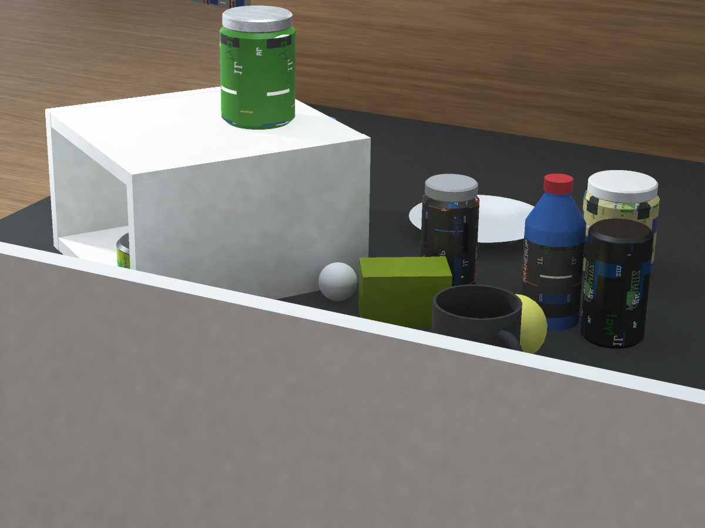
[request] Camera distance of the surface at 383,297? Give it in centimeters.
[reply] 157.6 centimeters
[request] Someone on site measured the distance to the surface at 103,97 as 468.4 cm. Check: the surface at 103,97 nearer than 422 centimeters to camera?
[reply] no
